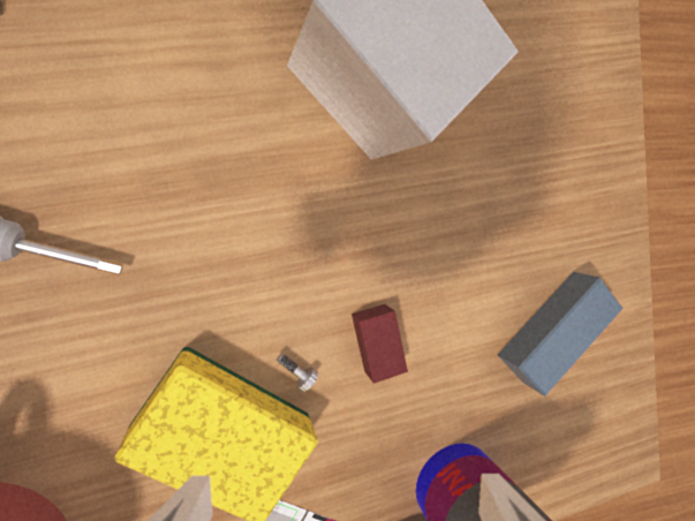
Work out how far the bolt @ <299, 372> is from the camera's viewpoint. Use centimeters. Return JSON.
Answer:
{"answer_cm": 25.5}
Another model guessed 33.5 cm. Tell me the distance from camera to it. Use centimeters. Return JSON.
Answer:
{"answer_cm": 25.5}
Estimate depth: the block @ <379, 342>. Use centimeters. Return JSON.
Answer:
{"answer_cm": 25.6}
